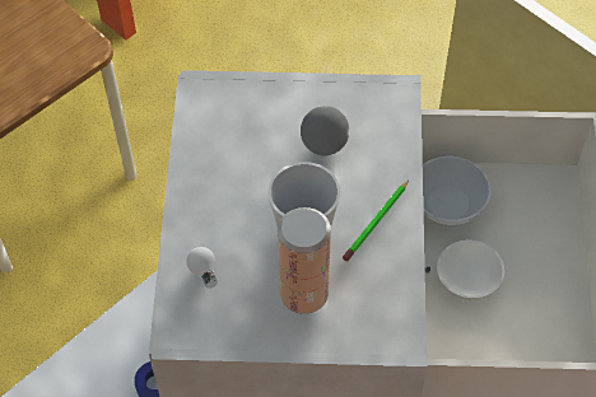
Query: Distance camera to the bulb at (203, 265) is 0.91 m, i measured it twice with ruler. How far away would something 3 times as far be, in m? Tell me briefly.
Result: That comes to 2.73 m.
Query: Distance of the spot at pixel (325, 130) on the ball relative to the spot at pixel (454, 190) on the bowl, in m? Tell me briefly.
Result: It comes to 0.18 m.
